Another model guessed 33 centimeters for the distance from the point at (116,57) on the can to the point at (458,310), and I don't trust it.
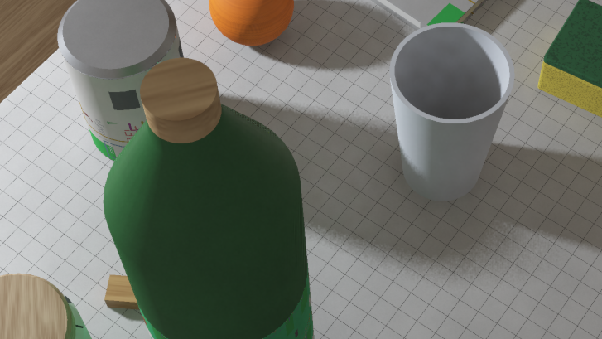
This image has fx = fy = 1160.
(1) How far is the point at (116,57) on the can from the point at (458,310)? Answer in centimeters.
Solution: 26.6 centimeters
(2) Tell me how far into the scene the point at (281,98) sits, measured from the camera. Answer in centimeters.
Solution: 82.8 centimeters
